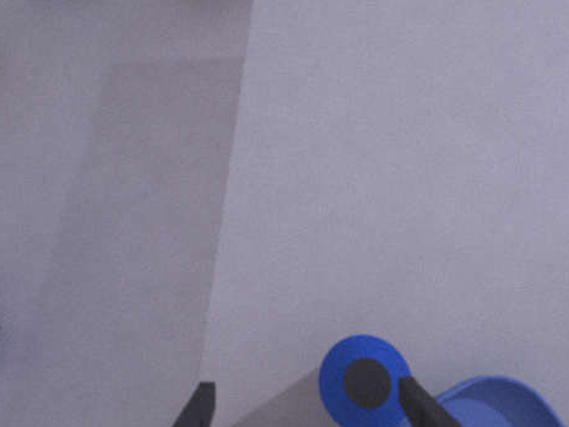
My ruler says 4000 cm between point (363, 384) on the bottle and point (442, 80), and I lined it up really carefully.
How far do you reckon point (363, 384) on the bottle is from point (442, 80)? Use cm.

About 40.4 cm, going by the photo. Is 4000 cm a typo?

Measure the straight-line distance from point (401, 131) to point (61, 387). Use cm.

137 cm.

